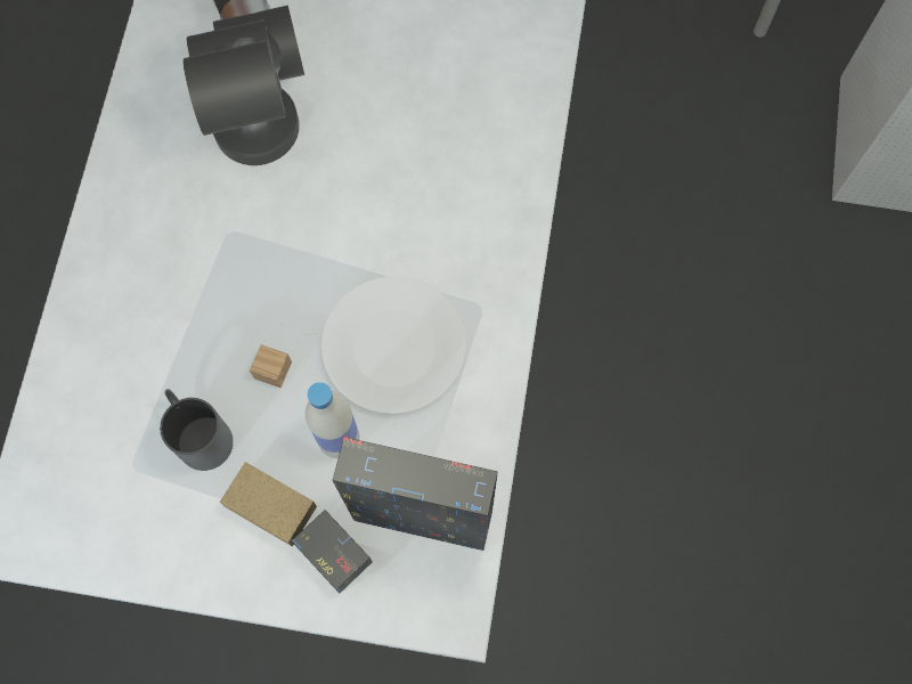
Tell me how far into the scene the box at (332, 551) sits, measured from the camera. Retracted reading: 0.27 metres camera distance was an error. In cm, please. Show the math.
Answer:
True span: about 9.5 cm
Opposite edges: (308, 526), (356, 577)
Apparent span = sqrt((356 - 308)^2 + (577 - 526)^2) = 70 px
Focal length: about 1160 px
Distance from the camera = focal length * true span / apparent span = 1160 * 9.5 / 70 = 157.4 cm
